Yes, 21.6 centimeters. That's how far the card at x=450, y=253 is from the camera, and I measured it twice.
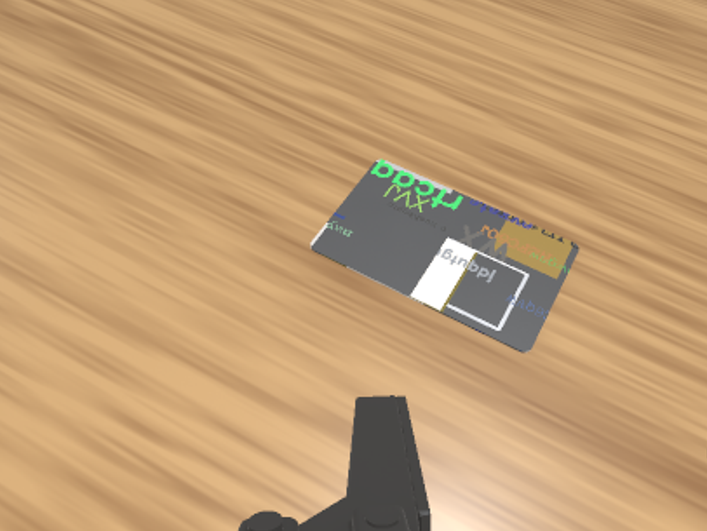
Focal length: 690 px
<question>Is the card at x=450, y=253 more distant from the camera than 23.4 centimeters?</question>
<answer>no</answer>
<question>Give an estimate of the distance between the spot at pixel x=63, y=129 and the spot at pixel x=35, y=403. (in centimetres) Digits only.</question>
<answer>10.5</answer>
